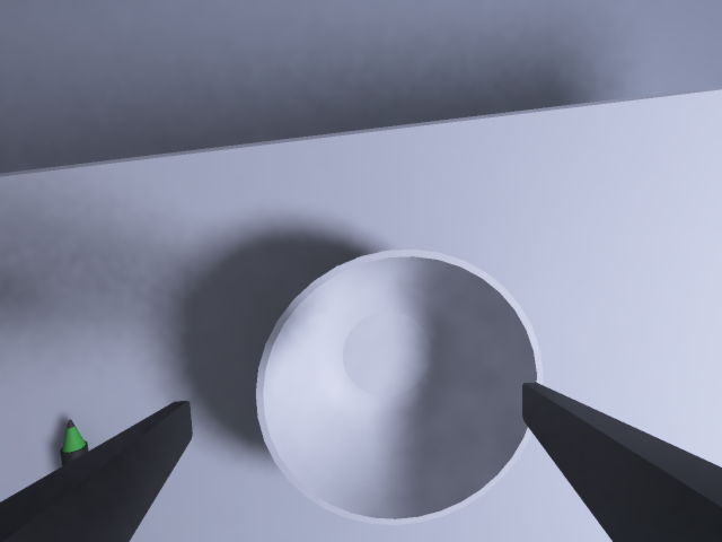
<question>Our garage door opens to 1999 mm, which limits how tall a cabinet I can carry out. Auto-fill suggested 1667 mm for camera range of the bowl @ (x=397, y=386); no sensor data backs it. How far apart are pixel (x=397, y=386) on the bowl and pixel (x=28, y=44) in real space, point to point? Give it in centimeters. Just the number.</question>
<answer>96.9</answer>
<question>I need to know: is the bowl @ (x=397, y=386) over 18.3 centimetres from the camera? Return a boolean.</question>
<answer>True</answer>
